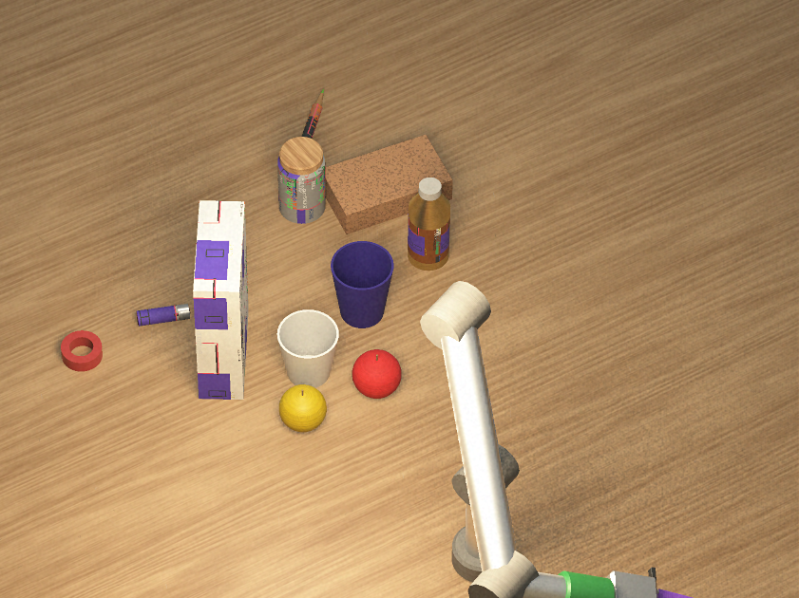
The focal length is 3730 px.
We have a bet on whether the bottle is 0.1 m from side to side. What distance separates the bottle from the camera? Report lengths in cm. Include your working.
True span ≈ 5.6 cm
Edge pixels: (408, 224), (449, 224)
Apparent span = 449 − 408 = 41 px
Distance from the camera = focal length × true span ÷ apparent span = 3730 × 5.6 ÷ 41 = 509.5 cm
